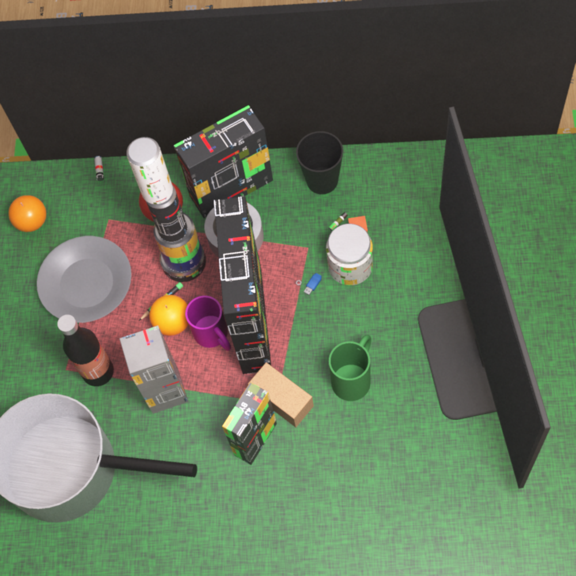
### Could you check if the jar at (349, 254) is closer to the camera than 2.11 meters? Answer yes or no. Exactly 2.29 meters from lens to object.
no

